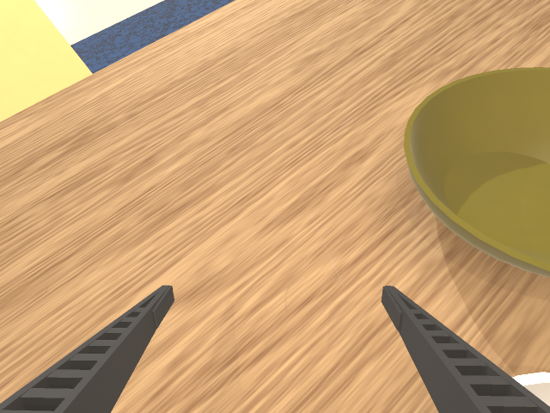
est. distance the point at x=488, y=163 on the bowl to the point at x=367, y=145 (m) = 0.077
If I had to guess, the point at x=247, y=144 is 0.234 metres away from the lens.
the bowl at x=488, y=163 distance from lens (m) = 0.167
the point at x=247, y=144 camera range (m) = 0.227
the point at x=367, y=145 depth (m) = 0.2
